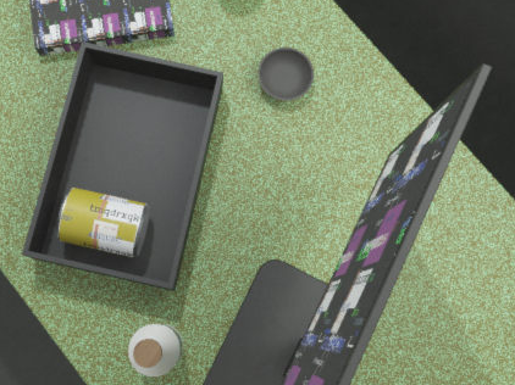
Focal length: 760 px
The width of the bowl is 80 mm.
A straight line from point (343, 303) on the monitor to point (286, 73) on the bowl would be 465 mm long.
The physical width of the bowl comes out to 80 mm.
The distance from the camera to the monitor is 735 mm.
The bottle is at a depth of 809 mm.
